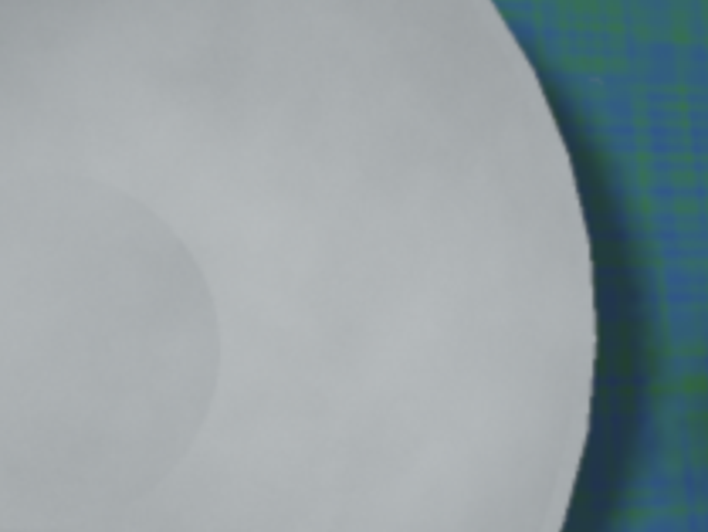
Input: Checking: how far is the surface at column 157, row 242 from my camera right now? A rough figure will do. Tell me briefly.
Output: Measured from the camera, the surface at column 157, row 242 is 23 cm away.
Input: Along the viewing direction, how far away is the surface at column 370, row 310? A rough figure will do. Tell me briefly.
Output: Measured from the camera, the surface at column 370, row 310 is 23 cm away.
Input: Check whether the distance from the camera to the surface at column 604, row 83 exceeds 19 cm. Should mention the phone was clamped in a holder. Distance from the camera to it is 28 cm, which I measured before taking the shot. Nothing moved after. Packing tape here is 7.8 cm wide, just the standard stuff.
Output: Yes.
